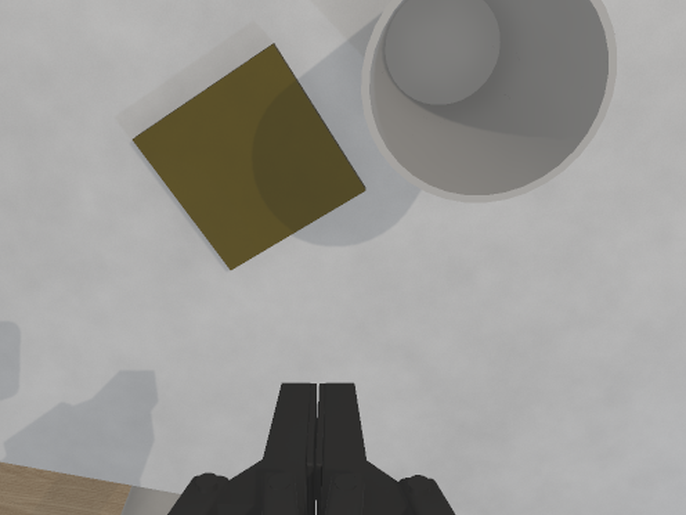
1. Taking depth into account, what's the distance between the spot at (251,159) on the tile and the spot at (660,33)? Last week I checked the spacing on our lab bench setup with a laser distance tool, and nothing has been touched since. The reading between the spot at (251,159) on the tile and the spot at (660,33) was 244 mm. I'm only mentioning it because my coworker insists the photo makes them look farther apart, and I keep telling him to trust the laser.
244 mm
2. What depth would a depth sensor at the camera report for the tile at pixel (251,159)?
406 mm
